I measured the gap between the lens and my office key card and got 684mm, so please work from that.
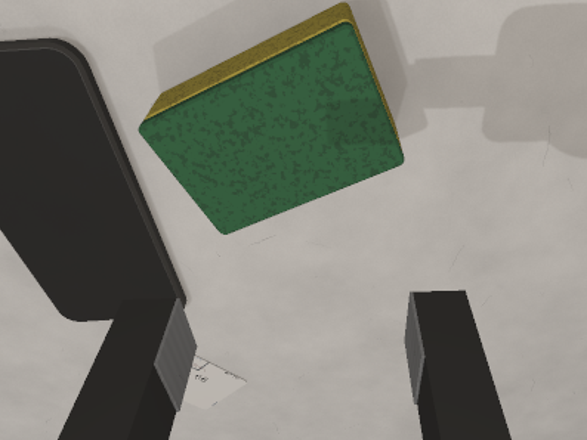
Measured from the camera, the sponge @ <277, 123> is 183mm away.
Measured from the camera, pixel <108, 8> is 197mm away.
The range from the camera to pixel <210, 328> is 307mm.
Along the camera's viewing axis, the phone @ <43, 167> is 231mm out.
